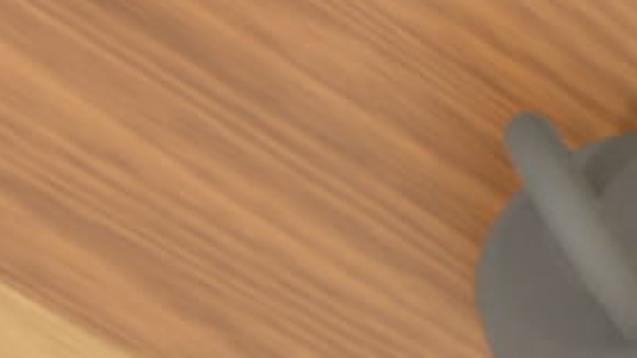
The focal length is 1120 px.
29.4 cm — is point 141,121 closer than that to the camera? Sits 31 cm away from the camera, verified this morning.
No.
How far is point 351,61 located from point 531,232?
Roughly 6.8 cm.
